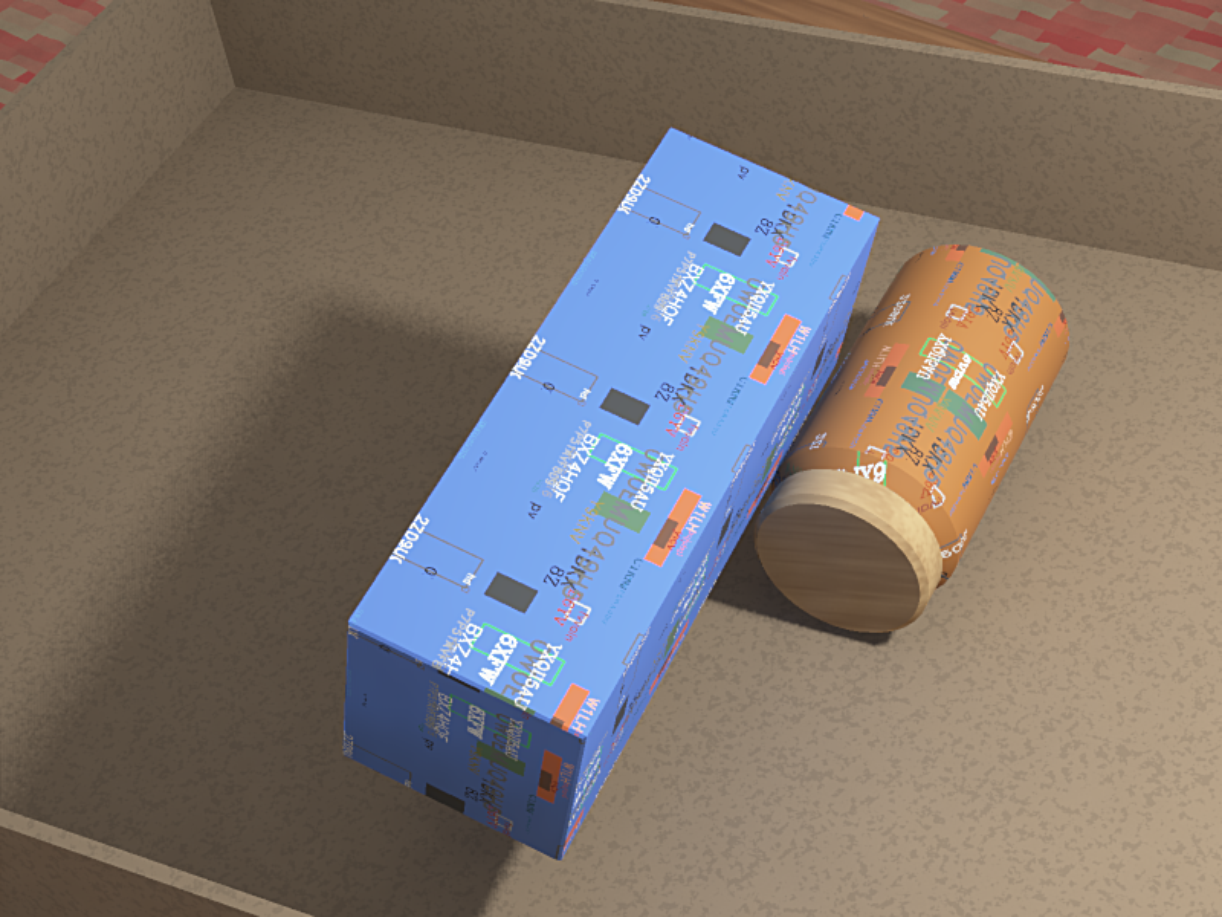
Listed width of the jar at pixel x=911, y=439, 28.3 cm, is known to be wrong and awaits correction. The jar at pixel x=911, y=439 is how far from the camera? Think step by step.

Physical size ≈ 6.0 cm
Edge pixels: (825, 390), (998, 484)
Size in pixels = √((998 - 825)² + (484 - 390)²) = 197 px
Focal length ≈ 2530 px
Distance = focal length · physical size / size in pixels = 2530 · 6.0 / 197 = 77.1 cm
